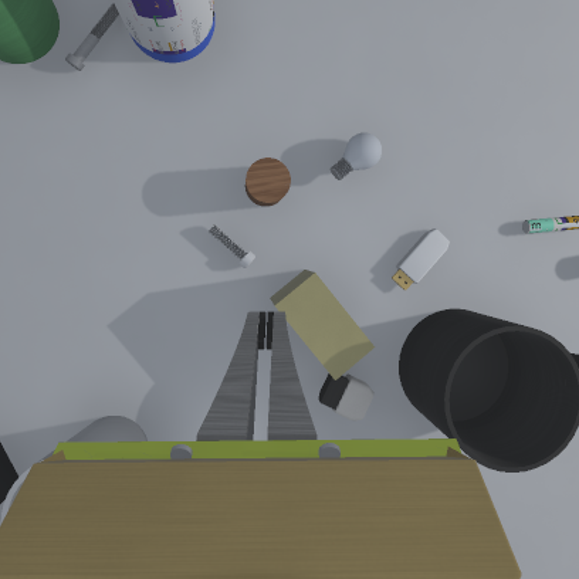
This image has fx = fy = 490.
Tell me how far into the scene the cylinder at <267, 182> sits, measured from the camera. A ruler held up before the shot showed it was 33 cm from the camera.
33 cm
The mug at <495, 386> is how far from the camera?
39 cm
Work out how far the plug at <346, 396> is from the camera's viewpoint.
36.4 cm
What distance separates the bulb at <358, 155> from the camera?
34.3 cm
